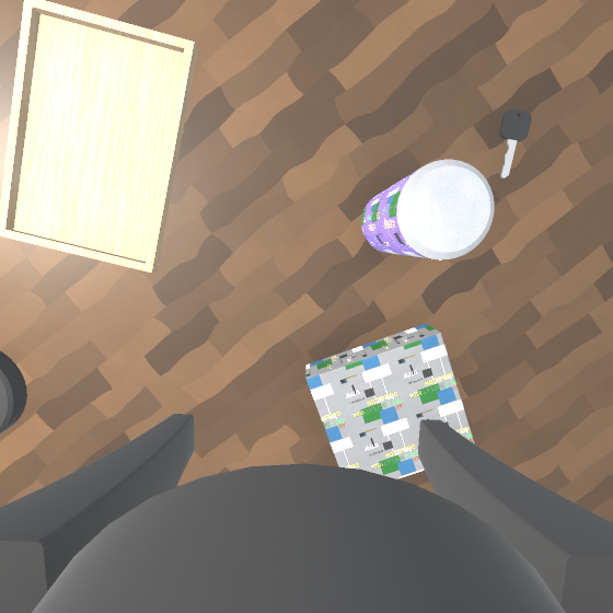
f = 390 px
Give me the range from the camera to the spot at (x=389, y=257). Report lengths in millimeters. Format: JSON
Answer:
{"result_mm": 343}
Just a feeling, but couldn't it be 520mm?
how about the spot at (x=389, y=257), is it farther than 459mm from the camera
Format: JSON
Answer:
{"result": false}
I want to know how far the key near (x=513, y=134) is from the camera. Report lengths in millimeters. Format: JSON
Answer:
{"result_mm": 324}
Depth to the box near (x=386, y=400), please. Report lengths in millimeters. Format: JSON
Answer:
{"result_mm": 323}
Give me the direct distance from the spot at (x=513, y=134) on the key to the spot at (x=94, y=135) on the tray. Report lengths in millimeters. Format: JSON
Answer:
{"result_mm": 349}
